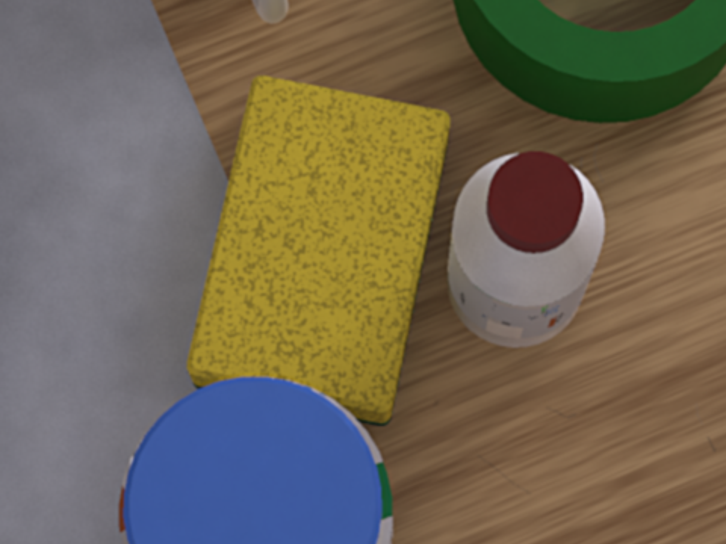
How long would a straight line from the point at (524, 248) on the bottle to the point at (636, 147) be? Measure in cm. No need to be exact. Approx. 13 centimetres.
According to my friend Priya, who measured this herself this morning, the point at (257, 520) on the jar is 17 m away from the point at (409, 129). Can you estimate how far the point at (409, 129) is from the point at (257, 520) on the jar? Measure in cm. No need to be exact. About 17 centimetres, going by the photo. Is 17 m a typo?
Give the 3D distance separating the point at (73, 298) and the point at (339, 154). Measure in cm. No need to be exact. Approx. 11 centimetres.
